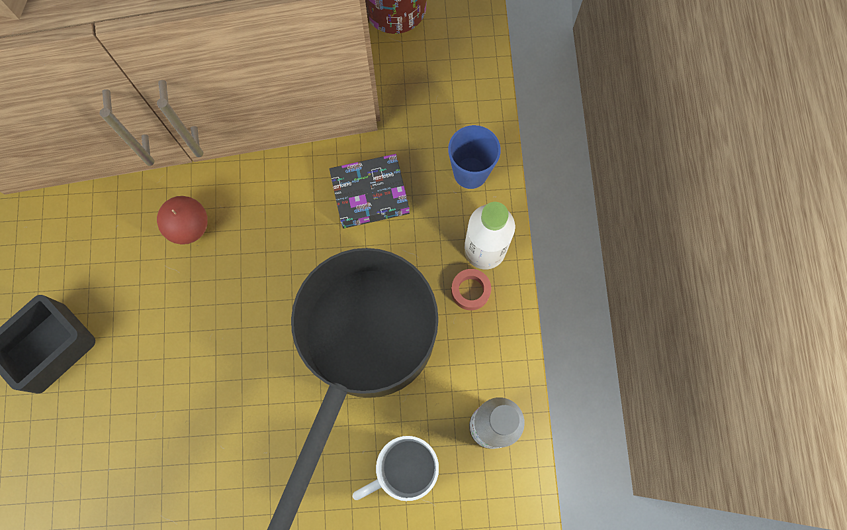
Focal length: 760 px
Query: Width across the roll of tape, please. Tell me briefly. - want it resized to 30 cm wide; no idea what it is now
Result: The roll of tape: about 4.9 cm.
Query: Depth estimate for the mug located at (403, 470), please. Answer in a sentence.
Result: The depth is 92.5 cm.
